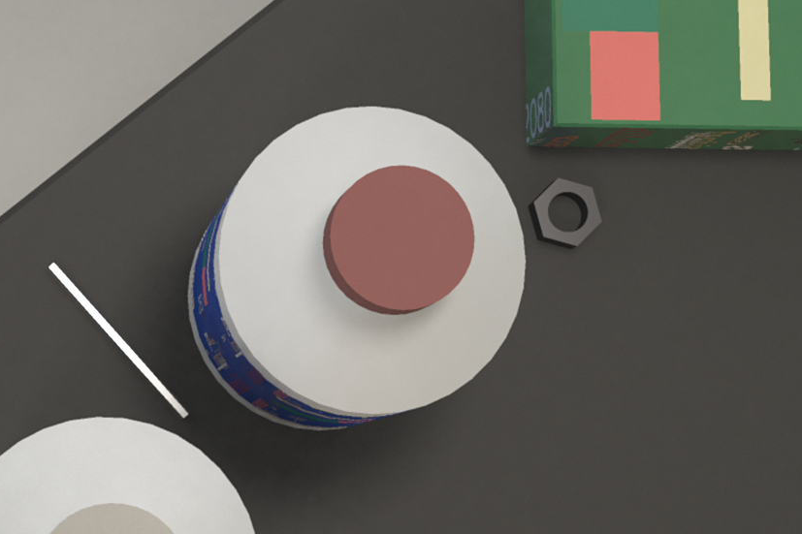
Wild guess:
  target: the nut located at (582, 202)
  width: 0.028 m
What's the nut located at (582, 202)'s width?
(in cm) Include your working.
Depth ≈ 66.7 cm
Endpoints: (538, 239), (591, 187)
Size in pixels = √((591 - 538)² + (239 - 187)²) = 74 px
Focal length ≈ 2560 px
Real size = depth × size in pixels / focal length = 66.7 × 74 / 2560 = 1.9 cm
